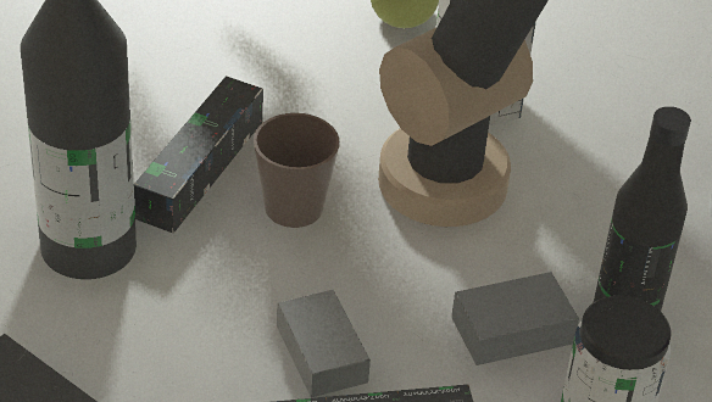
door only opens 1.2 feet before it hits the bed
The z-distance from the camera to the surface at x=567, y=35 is 6 feet.
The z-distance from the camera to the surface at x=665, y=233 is 4.7 feet.
